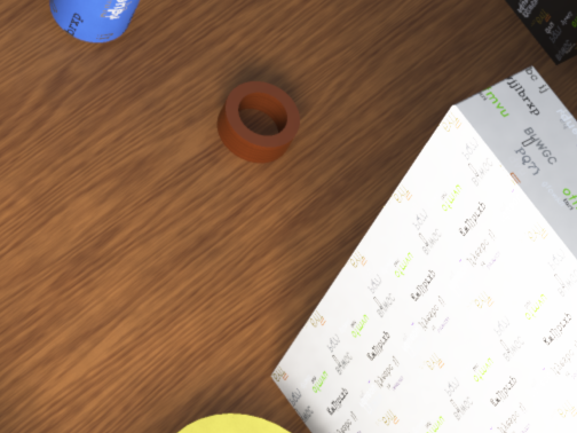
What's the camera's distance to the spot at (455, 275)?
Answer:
121.4 cm
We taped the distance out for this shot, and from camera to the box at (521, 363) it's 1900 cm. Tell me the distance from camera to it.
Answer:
About 120 cm, going by the photo. Is 1900 cm a typo?
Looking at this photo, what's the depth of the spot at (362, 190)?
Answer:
149 cm
